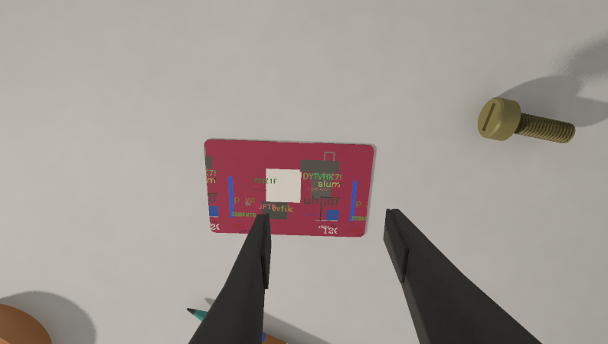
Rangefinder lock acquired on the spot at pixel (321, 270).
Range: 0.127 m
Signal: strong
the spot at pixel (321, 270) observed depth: 0.127 m
